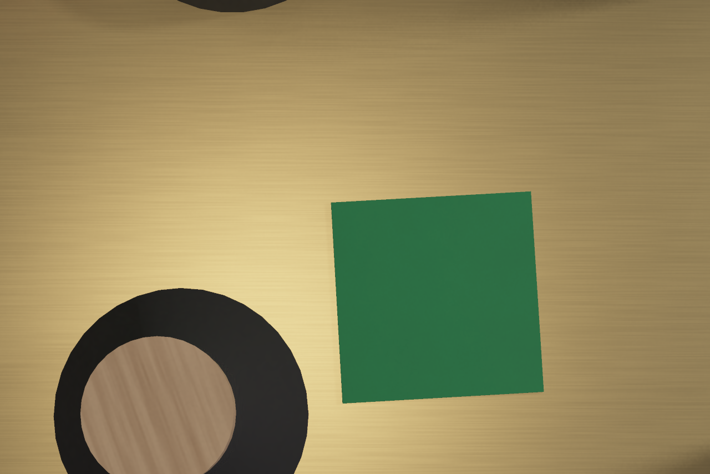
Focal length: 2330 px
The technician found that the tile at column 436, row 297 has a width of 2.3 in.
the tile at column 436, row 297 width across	2.3 in.
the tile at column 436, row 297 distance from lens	26.8 in.
